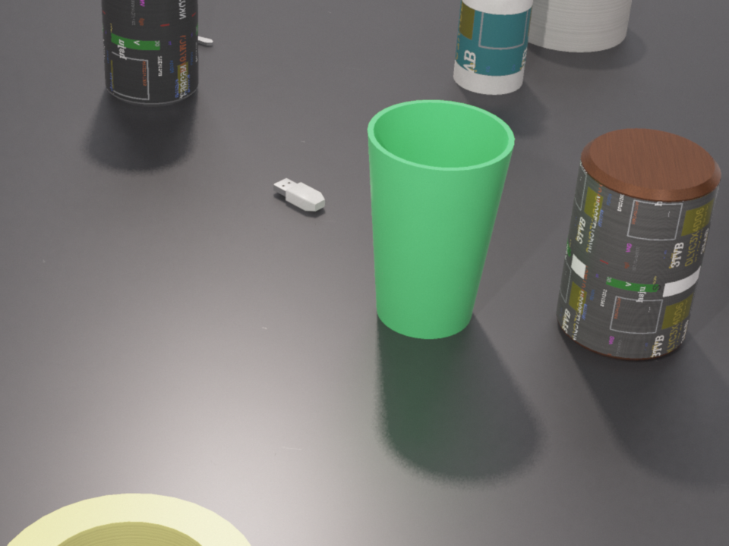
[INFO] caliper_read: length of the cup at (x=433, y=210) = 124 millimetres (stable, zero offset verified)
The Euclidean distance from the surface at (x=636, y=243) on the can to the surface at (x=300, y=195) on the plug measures 230 millimetres.
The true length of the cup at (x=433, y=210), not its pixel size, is 124 millimetres.
